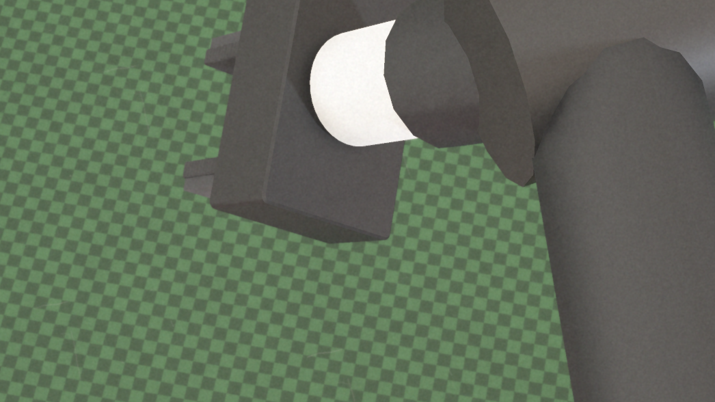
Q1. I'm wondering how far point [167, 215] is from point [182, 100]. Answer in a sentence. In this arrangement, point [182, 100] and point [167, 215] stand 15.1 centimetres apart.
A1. That's given as 15.1 centimetres.

